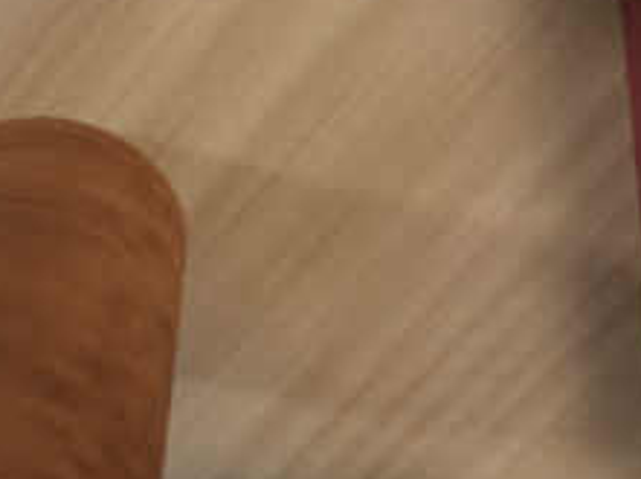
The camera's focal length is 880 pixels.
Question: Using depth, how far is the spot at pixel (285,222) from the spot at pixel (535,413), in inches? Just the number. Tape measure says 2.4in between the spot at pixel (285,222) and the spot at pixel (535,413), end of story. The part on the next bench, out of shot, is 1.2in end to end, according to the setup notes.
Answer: 2.4

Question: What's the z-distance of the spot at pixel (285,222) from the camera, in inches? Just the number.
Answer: 5.4

